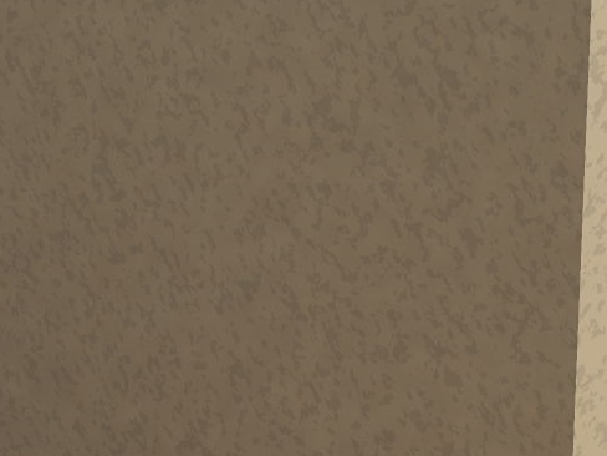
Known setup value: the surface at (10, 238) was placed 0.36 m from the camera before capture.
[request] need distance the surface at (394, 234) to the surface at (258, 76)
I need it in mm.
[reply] I get 22 mm.
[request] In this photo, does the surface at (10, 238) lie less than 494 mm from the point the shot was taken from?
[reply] Yes.
